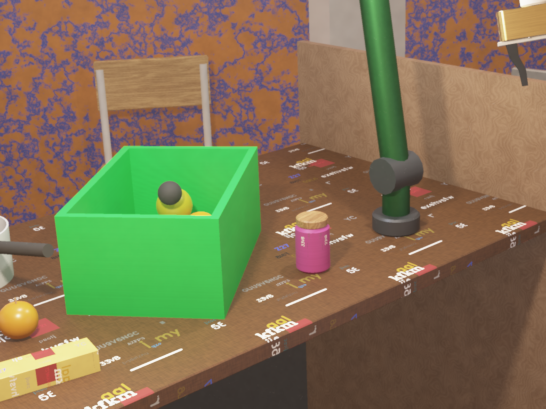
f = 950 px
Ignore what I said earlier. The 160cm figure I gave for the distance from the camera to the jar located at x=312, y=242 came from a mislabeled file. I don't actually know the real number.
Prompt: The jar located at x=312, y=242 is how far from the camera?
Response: about 162cm

